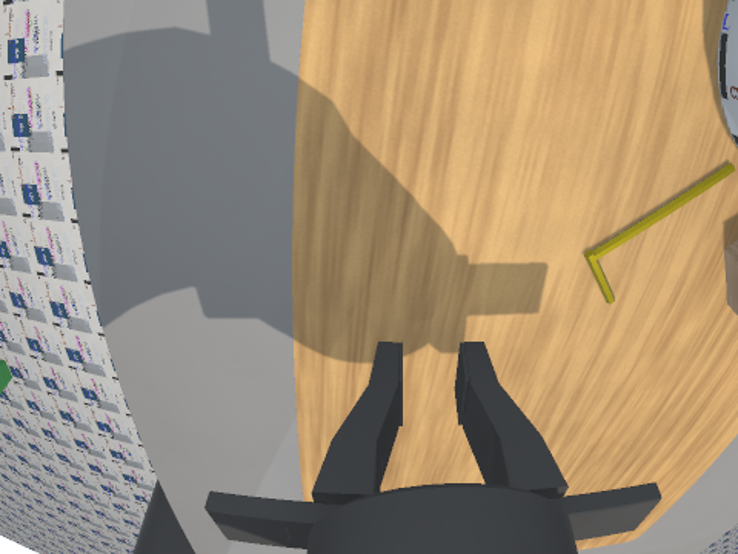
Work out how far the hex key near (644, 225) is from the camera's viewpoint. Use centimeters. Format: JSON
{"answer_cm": 12.9}
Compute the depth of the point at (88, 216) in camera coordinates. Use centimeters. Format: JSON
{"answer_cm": 13.8}
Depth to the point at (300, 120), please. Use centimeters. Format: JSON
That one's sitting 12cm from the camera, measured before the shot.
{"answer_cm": 12}
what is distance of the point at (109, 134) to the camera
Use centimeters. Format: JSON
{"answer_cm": 12.2}
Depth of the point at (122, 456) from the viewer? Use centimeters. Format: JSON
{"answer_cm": 170.6}
